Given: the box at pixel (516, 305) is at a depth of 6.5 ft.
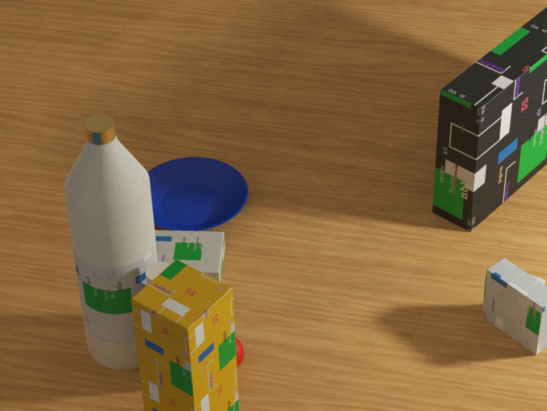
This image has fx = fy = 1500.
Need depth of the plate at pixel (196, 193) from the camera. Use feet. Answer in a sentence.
The depth is 7.4 ft.
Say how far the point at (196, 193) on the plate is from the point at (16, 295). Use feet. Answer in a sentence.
It comes to 1.1 ft.
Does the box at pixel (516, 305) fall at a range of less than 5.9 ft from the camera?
nope
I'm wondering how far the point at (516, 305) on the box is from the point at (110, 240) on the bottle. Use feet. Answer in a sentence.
It comes to 1.8 ft.
